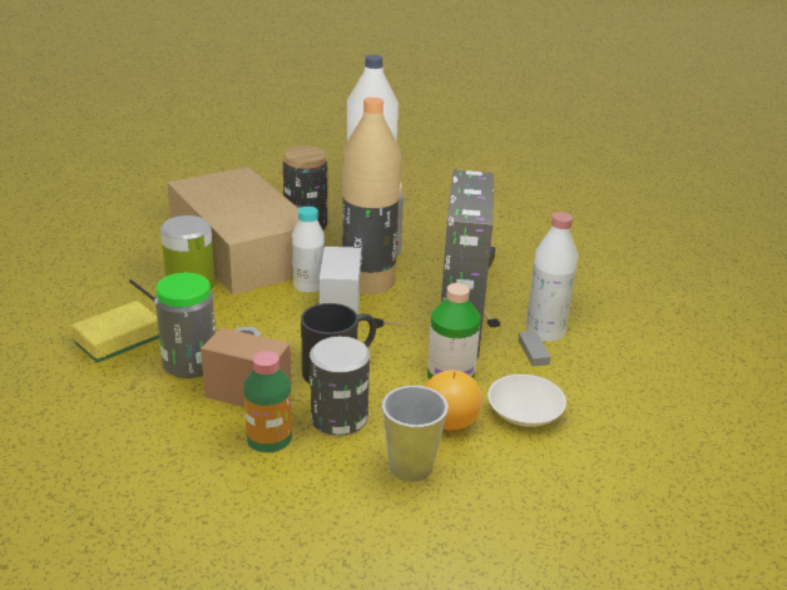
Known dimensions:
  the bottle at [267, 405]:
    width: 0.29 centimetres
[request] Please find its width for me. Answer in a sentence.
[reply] 0.29 centimetres can't be right. It looks like about 5.3 centimetres.
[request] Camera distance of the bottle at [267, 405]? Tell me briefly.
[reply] 106.3 centimetres from the camera.
